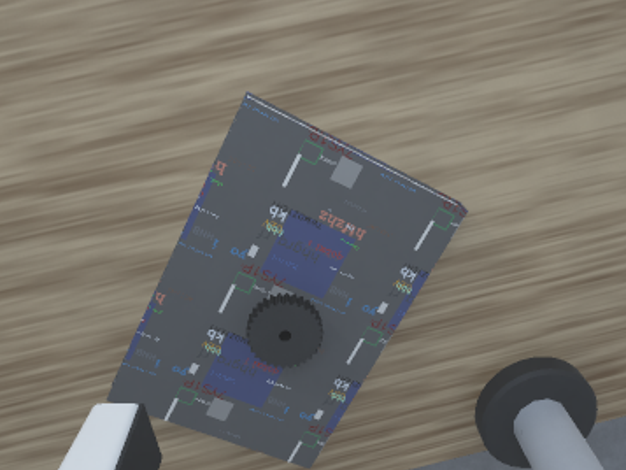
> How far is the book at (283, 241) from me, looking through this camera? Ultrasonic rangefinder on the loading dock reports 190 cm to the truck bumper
42.5 cm
